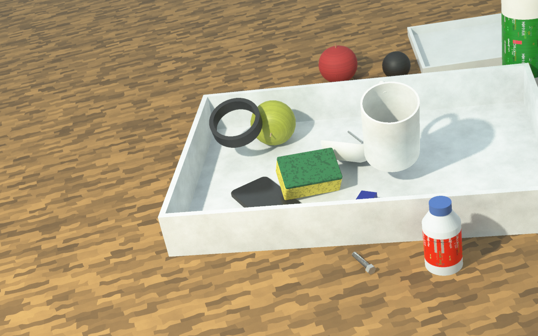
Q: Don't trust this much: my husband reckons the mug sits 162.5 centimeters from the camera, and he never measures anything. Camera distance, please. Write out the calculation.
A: Actual size: about 8.6 cm
Opposite edges: (362, 126), (419, 126)
Size in pixels = 419 - 362 = 57 px
Focal length: about 810 px
Distance = focal length * actual size / size in pixels = 810 * 8.6 / 57 = 122.2 cm
